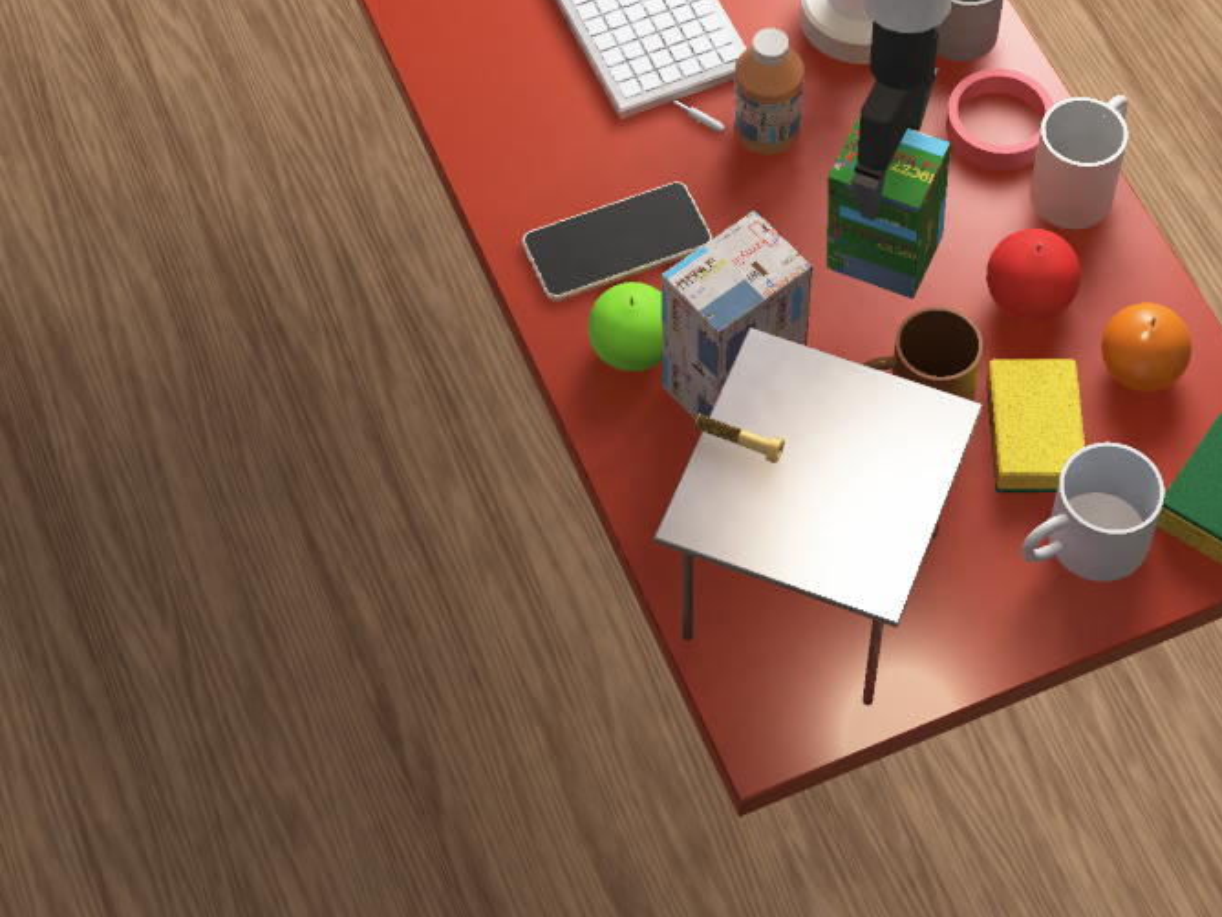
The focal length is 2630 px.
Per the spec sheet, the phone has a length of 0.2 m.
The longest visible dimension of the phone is 0.2 m.
